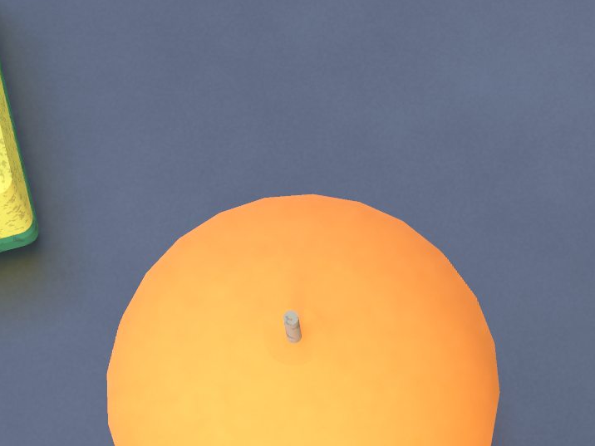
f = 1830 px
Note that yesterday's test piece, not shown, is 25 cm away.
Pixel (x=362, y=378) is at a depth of 30.6 cm.
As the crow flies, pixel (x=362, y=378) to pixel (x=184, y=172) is 9.9 cm.
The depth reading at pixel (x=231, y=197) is 38.8 cm.
